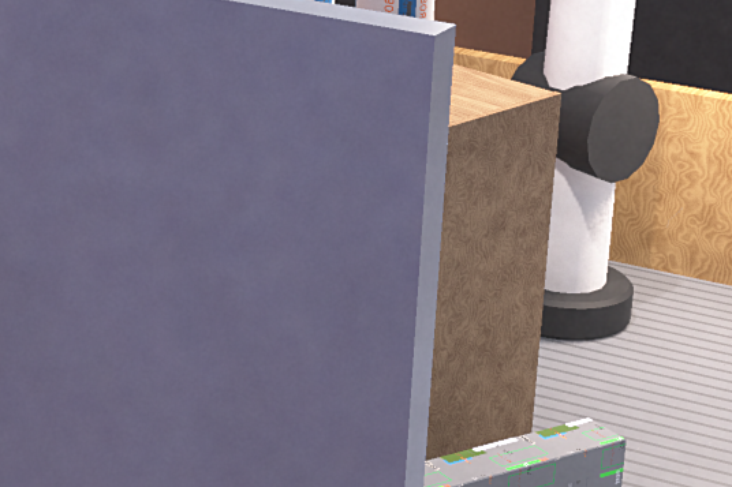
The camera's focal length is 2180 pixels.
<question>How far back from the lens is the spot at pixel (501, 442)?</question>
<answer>1469mm</answer>
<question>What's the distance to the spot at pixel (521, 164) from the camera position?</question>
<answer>1522mm</answer>
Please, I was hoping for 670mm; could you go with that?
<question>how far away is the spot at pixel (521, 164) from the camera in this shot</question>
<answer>1522mm</answer>
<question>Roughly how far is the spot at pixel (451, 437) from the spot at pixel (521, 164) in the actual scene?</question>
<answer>200mm</answer>
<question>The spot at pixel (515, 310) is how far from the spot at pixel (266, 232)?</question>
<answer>705mm</answer>
